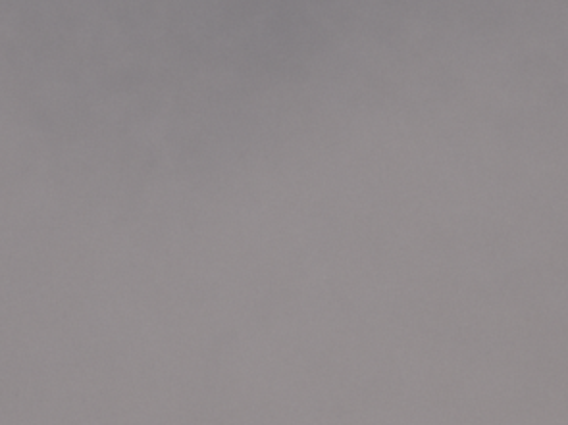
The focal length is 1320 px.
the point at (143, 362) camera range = 16.2 cm
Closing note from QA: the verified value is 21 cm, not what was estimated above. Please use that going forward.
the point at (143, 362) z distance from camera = 21 cm
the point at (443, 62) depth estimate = 19.2 cm
